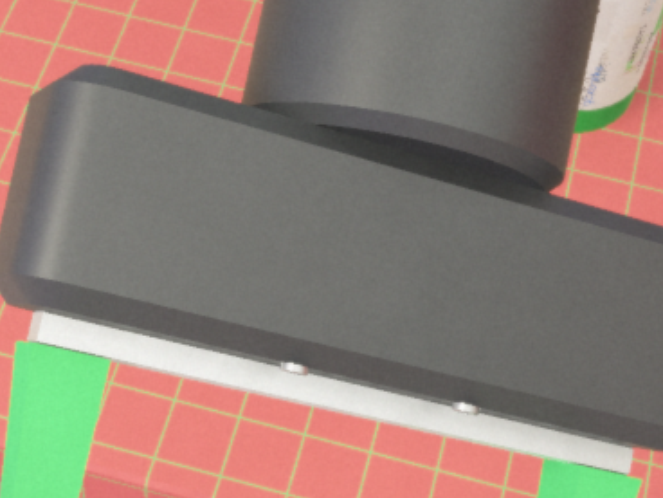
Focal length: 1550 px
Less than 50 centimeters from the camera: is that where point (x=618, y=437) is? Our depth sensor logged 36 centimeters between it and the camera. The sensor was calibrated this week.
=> Yep.
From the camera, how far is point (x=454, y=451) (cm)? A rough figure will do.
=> The camera is 67 centimeters from point (x=454, y=451).
